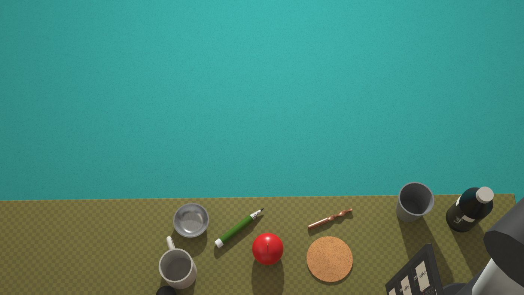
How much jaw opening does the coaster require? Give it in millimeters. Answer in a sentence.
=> The physical width of the coaster comes out to 97 mm.
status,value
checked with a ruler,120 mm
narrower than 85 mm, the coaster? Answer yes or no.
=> No.
